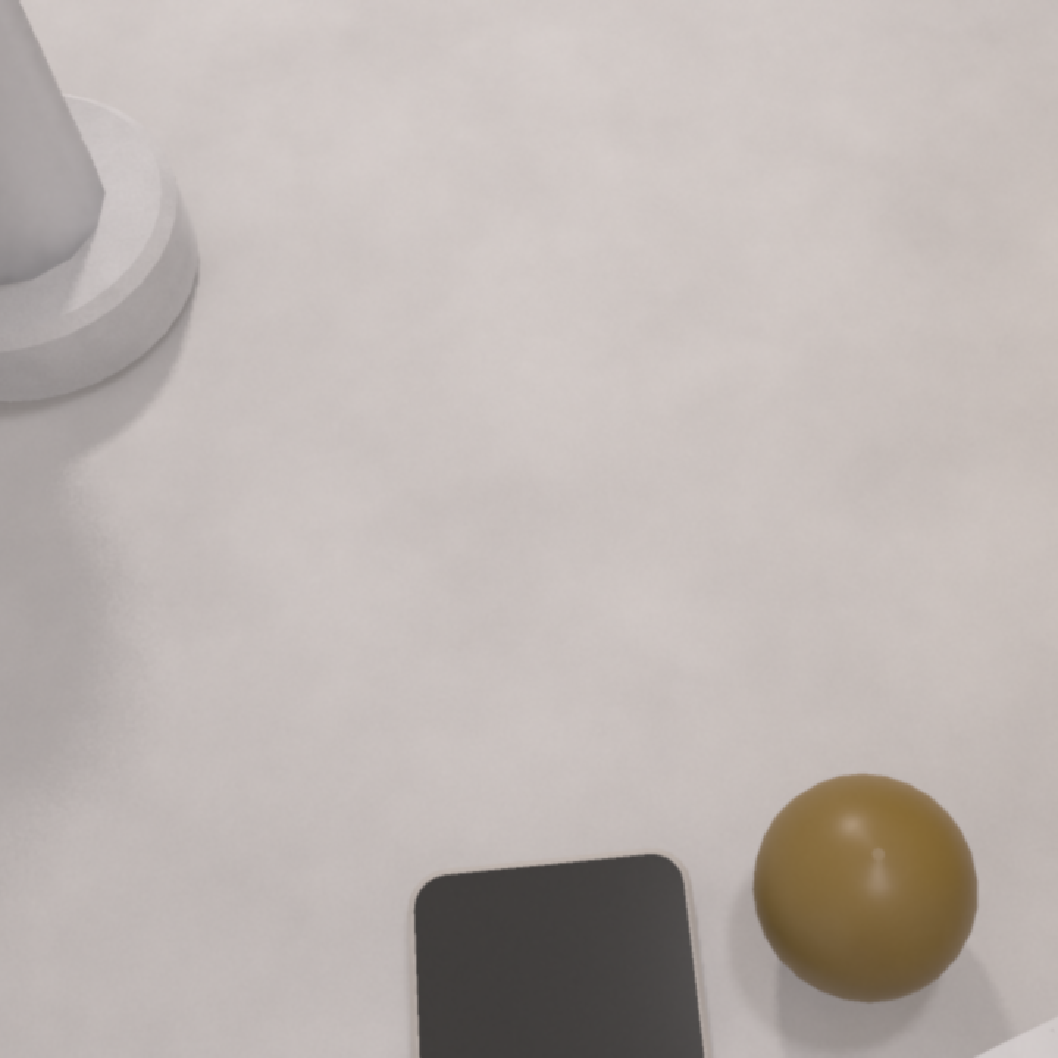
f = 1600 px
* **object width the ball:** 5 cm
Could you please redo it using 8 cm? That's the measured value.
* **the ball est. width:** 8 cm
